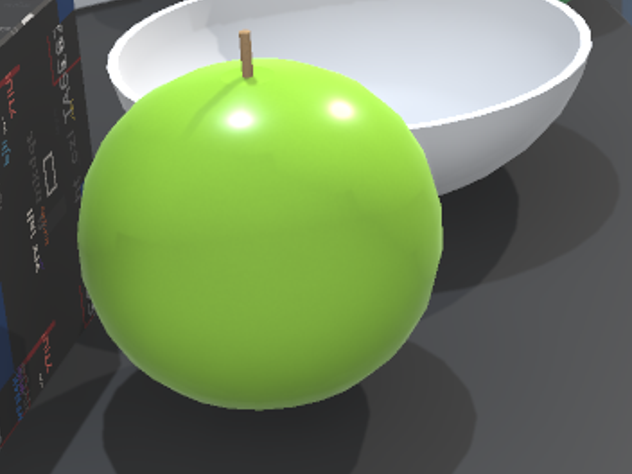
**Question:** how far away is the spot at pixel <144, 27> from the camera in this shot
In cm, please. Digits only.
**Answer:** 55.2

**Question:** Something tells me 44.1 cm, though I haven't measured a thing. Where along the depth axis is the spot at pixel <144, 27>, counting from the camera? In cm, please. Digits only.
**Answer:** 55.2

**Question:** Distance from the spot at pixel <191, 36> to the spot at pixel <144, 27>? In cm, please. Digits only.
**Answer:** 2.2

